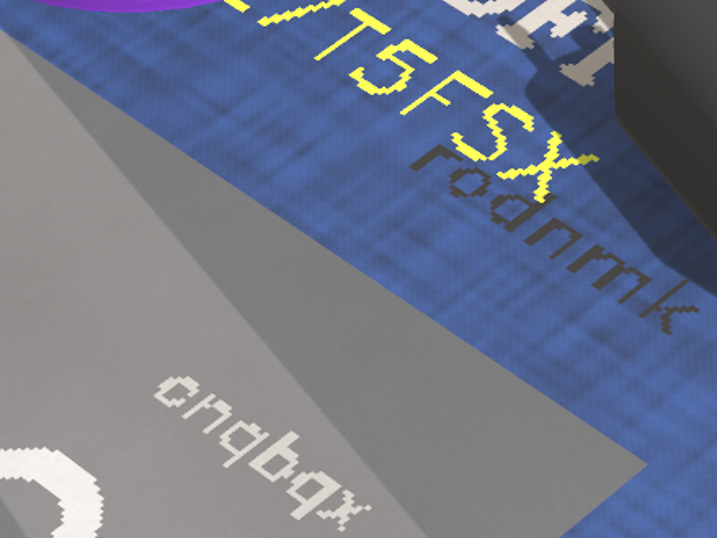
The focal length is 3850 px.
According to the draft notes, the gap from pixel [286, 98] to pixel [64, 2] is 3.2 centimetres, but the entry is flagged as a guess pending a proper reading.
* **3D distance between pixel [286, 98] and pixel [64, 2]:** 3.9 centimetres
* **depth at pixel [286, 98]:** 54.3 centimetres
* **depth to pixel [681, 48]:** 50.1 centimetres
